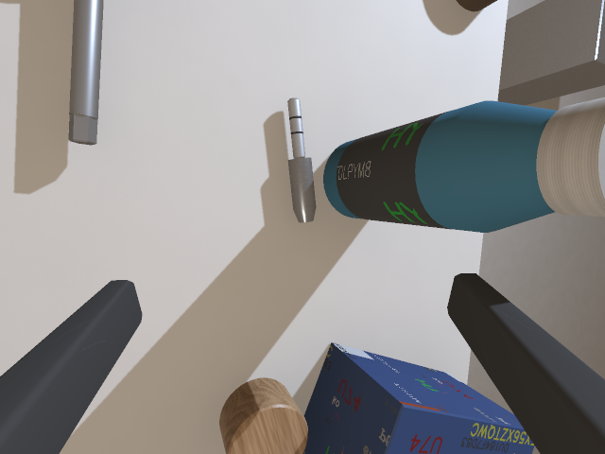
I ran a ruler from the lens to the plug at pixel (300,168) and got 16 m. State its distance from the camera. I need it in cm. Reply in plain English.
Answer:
It looks closer to 16 cm, so I'd double-check that 16 m.
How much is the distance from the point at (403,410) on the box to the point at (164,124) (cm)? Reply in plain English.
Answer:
It comes to 16.2 cm.
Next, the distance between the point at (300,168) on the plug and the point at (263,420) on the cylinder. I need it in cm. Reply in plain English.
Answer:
Around 12.1 cm, point to point.
